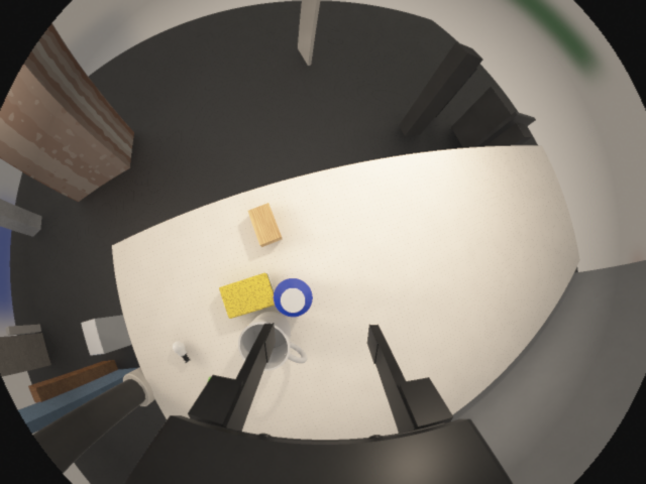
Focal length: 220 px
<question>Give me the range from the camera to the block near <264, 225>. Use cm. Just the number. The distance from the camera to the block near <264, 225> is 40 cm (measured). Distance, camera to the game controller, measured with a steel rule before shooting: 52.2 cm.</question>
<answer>40</answer>
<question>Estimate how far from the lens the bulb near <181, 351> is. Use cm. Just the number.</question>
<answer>33.2</answer>
